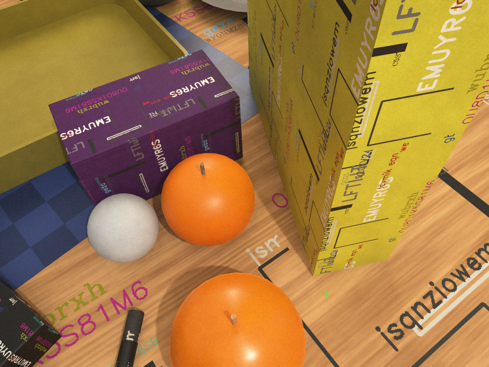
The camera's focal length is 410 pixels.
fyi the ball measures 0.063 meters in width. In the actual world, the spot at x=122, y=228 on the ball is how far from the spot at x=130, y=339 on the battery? 0.095 meters.
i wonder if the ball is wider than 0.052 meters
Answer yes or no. Yes.
